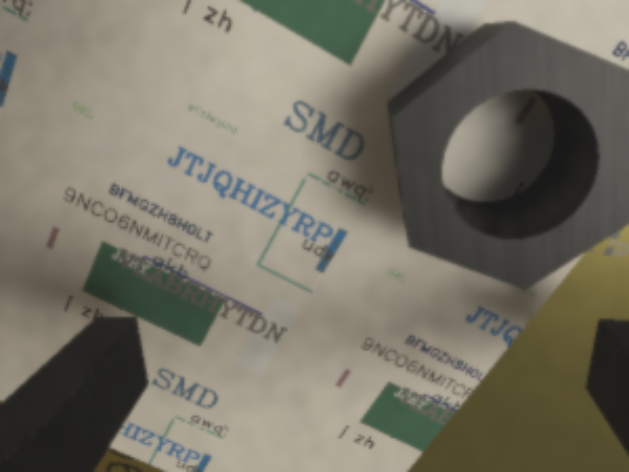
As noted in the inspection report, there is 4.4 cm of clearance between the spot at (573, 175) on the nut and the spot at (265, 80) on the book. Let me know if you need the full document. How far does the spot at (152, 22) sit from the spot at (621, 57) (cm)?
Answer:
6.5 cm
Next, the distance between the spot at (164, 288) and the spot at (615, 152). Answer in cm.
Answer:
7 cm
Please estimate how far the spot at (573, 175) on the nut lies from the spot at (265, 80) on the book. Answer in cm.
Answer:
4.4 cm
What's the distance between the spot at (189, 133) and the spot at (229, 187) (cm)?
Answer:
1 cm
